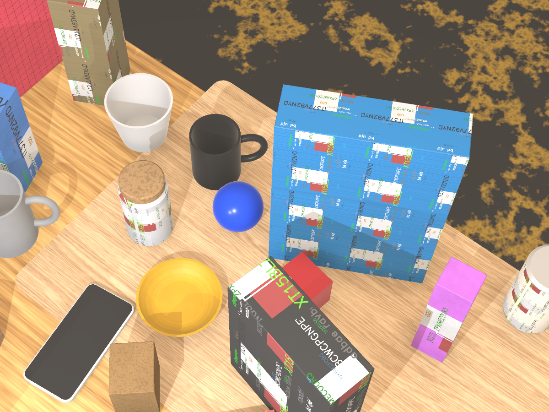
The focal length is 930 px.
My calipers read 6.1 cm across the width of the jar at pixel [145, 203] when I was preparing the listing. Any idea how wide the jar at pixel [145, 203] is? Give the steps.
True span ≈ 6.1 cm (given)
No estimate is needed, so the answer is 6.1 cm.
